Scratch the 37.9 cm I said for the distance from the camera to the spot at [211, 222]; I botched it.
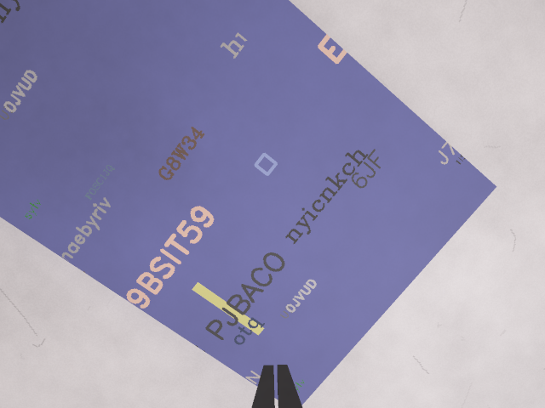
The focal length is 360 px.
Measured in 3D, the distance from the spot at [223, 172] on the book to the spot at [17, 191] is 9.8 cm.
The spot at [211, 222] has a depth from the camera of 18.1 cm.
